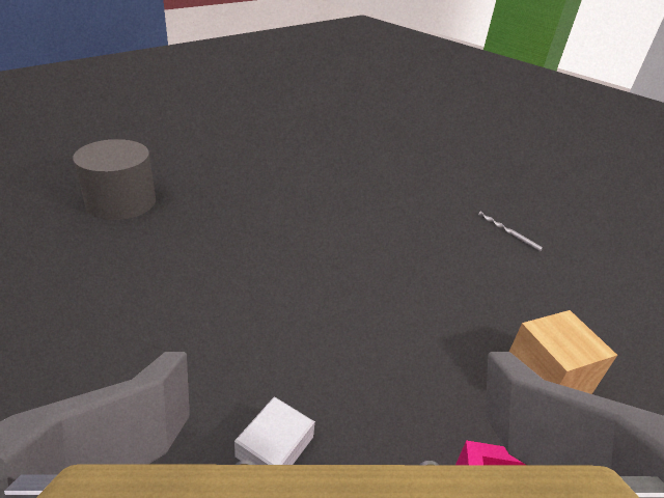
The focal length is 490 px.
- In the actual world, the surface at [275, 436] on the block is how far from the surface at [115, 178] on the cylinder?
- Approximately 219 millimetres.
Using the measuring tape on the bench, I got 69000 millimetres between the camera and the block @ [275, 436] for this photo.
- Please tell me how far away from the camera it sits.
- Roughly 216 millimetres. The 69000 millimetres figure must have the wrong number or unit.
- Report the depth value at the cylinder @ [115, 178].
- Roughly 340 millimetres from the viewpoint.
